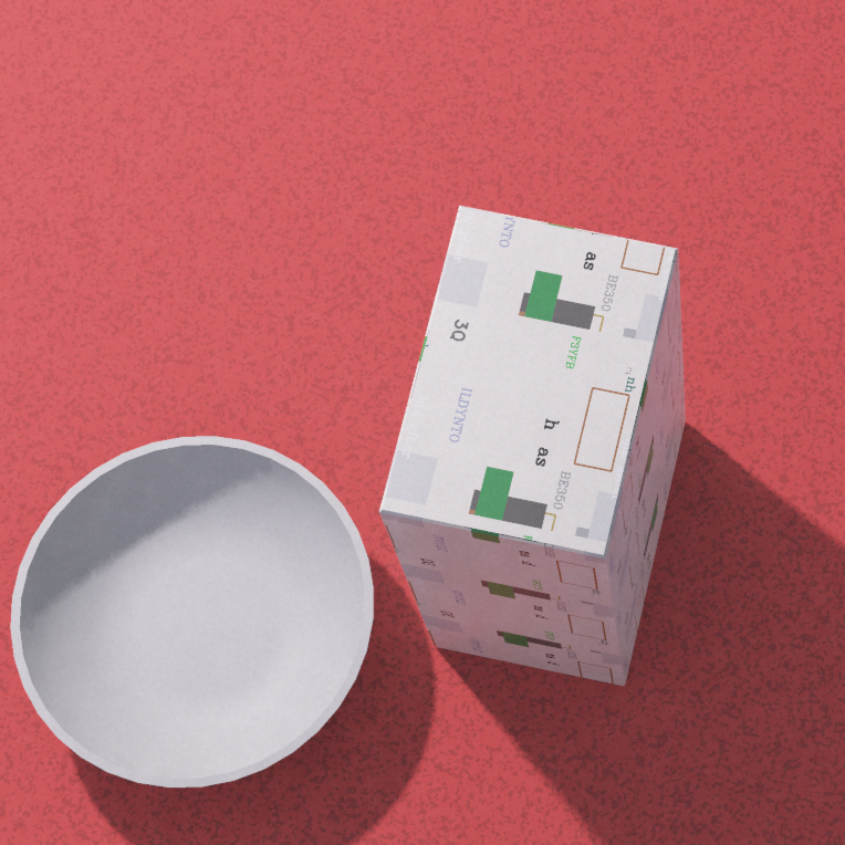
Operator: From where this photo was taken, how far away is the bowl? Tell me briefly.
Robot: I'd say 942 millimetres.
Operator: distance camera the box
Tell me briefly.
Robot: Roughly 796 millimetres from the viewpoint.
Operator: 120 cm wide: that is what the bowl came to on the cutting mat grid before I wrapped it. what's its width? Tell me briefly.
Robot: About 120 millimetres, going by the photo. Is 120 cm a typo?
